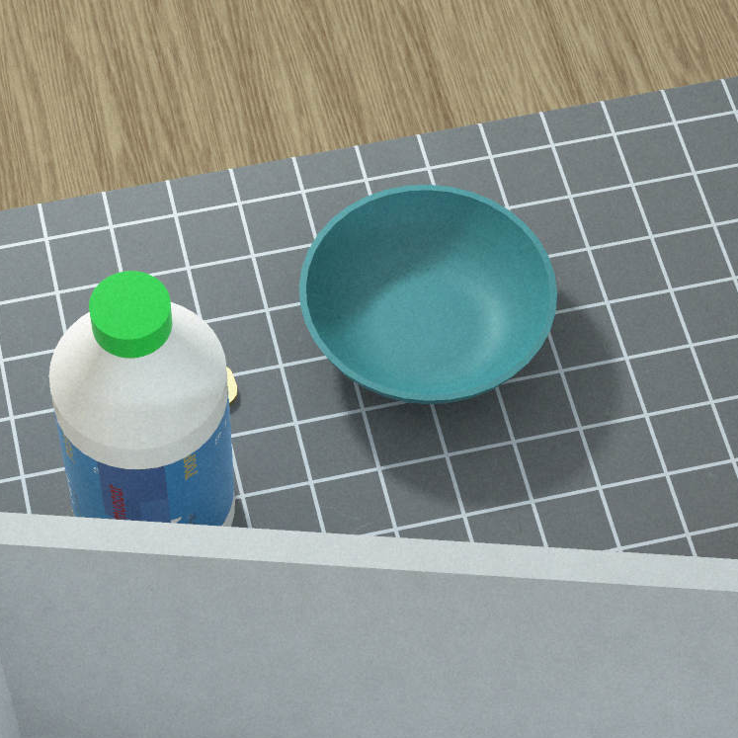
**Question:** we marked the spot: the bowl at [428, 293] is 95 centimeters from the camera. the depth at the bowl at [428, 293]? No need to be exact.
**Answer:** 95 centimeters

